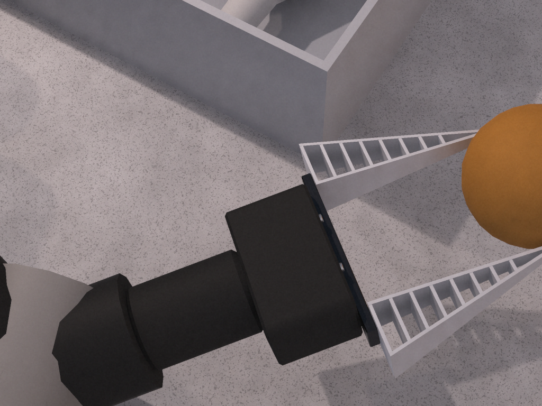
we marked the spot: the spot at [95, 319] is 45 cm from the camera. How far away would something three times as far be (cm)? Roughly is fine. 135 cm
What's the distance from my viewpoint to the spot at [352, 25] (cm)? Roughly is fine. 54 cm
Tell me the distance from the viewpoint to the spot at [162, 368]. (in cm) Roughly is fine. 47 cm
